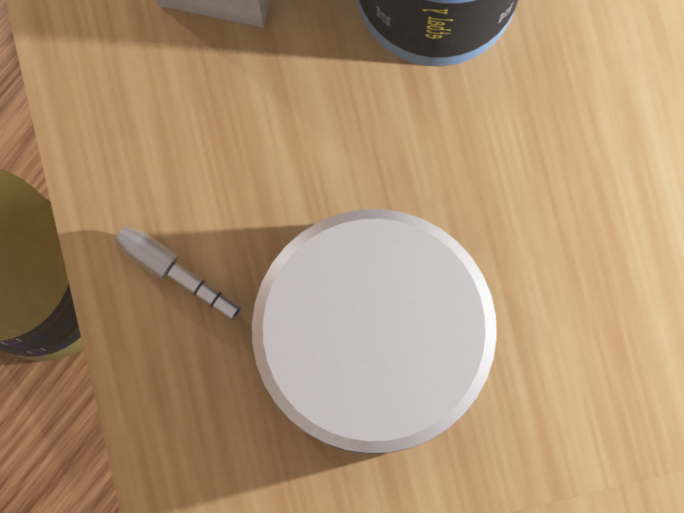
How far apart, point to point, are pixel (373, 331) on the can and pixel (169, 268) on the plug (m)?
~0.082 m
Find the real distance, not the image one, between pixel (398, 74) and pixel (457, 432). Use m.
~0.134 m
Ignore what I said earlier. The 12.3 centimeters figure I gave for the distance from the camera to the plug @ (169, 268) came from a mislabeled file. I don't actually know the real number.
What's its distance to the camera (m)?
~0.655 m
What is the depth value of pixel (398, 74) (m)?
~0.671 m
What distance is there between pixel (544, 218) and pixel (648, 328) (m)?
~0.055 m
